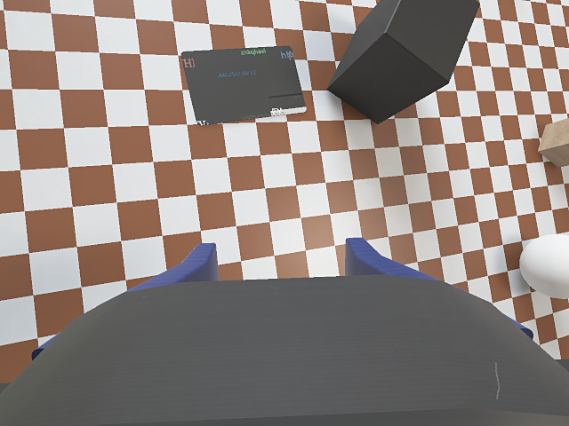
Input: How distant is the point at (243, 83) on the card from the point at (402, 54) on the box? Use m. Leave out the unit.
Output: 0.112
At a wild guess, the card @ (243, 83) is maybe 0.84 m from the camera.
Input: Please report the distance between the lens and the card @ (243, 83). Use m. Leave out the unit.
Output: 0.258
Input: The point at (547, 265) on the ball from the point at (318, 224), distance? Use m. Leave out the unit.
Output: 0.198
